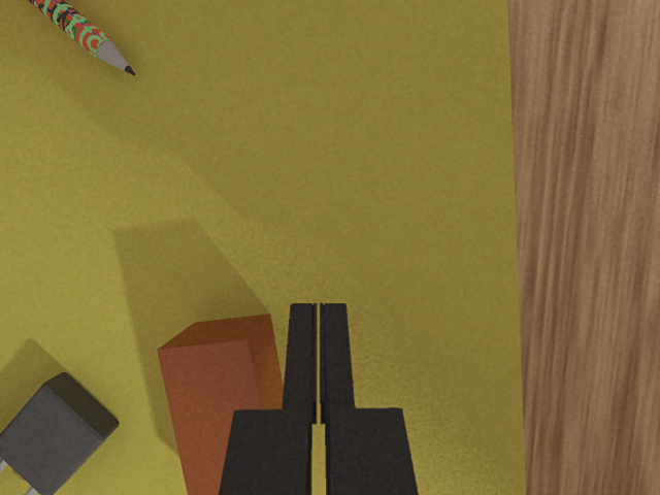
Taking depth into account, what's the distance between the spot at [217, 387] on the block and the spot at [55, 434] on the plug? roughly 4 inches
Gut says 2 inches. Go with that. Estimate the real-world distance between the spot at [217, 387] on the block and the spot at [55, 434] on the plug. roughly 4 inches
